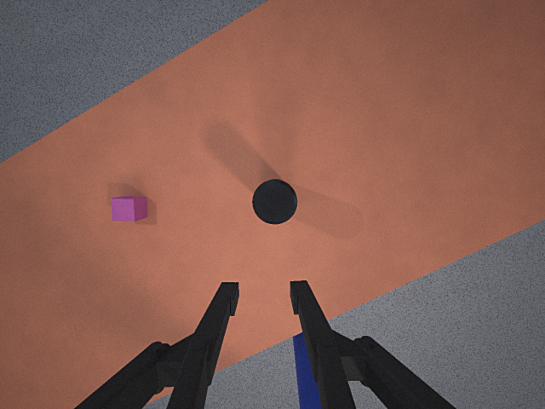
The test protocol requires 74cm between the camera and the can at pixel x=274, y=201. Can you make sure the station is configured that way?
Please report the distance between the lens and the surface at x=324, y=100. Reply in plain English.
About 35.2cm.

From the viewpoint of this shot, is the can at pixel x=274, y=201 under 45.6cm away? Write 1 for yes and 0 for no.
1

